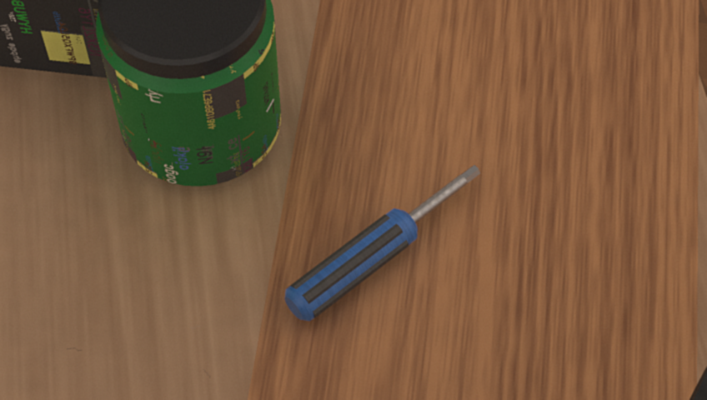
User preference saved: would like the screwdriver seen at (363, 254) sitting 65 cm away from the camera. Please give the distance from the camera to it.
71.5 cm

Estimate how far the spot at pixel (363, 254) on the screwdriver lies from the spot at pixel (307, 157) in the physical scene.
8.2 cm

